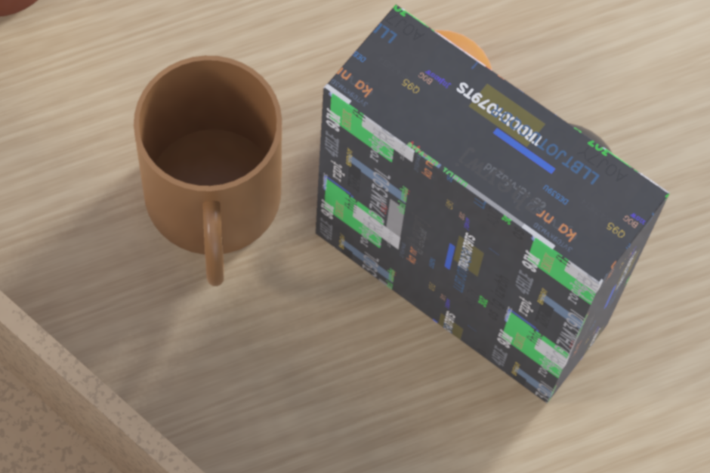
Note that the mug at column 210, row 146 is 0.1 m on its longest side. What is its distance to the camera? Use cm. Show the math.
Physical size ≈ 10.0 cm, as given
Opposite edges: (208, 55), (208, 281)
Size in pixels = 281 − 55 = 226 px
Focal length ≈ 2040 px
Depth = focal length × physical size / size in pixels = 2040 × 10.0 / 226 = 90.3 cm
